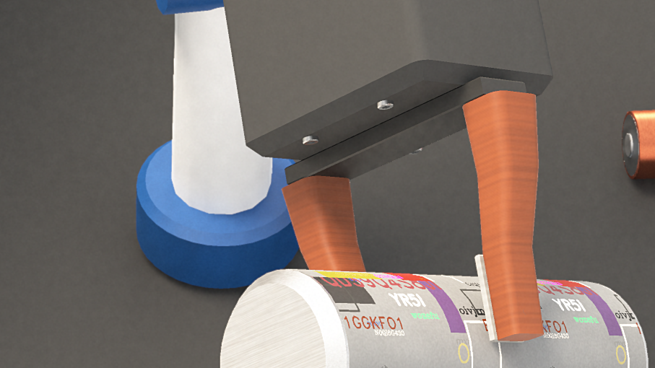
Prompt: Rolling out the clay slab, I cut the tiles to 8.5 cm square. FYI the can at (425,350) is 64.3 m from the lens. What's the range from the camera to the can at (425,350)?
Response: Roughly 64.3 cm. The 64.3 m figure must have the wrong number or unit.

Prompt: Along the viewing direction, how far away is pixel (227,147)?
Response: 100.1 cm

